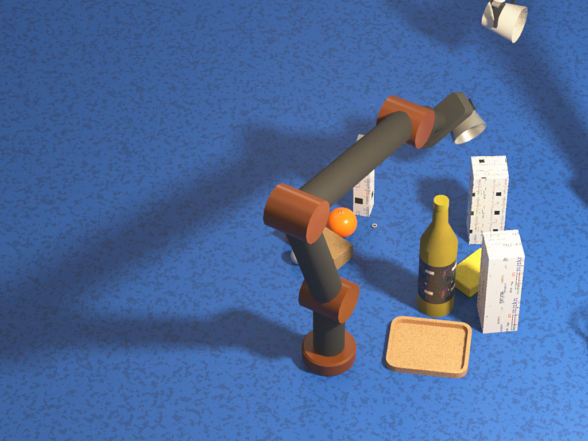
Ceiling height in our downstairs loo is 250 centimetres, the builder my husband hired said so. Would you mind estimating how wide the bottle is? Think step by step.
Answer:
Distance from the camera ≈ 389.8 cm
Edges: (419, 255), (456, 257)
Span in pixels = √((456 − 419)² + (257 − 255)²) = 37 px
Focal length ≈ 1940 px
Actual span = distance from the camera × span in pixels ÷ focal length = 389.8 × 37 ÷ 1940 = 7.4 cm
